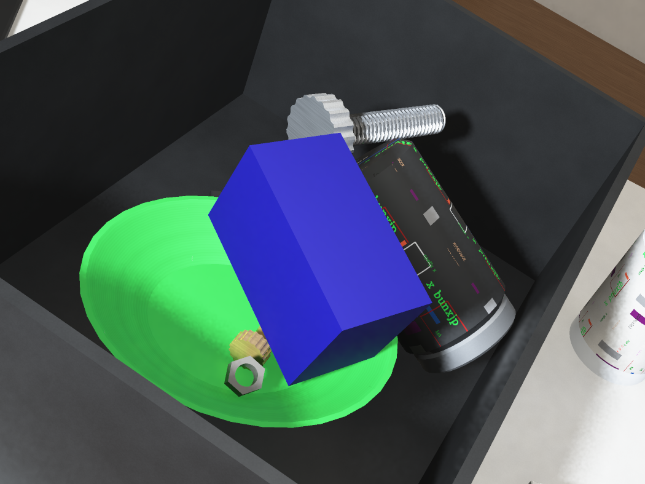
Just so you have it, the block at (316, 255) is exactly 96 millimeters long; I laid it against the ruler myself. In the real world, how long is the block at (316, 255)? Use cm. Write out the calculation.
Physical span ≈ 9.6 cm, as given
So the length is 9.6 cm.
